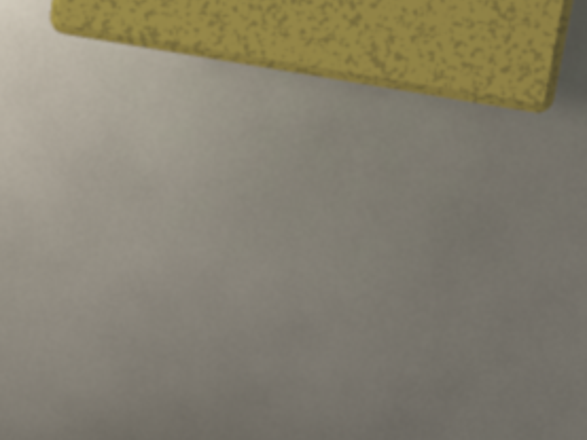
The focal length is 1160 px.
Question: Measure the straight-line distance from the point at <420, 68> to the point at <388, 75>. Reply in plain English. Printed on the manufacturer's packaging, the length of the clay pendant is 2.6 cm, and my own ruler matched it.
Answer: Measured in 3D, the distance from the point at <420, 68> to the point at <388, 75> is 0.6 cm.

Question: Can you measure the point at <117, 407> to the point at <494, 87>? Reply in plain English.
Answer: The distance from the point at <117, 407> to the point at <494, 87> is 11.3 cm.

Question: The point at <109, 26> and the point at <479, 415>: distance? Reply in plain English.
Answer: Measured in 3D, the distance from the point at <109, 26> to the point at <479, 415> is 11.4 cm.

